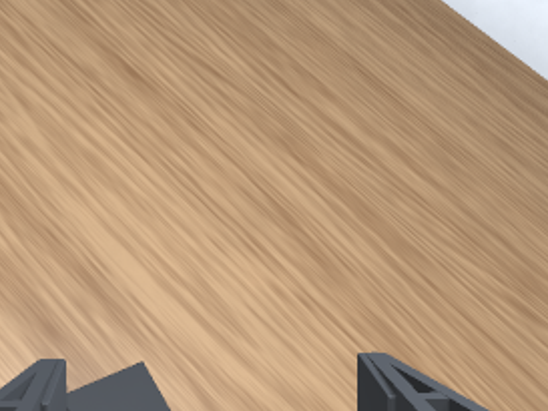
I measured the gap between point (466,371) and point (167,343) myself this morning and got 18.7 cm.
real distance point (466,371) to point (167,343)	18.7 cm
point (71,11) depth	53.9 cm
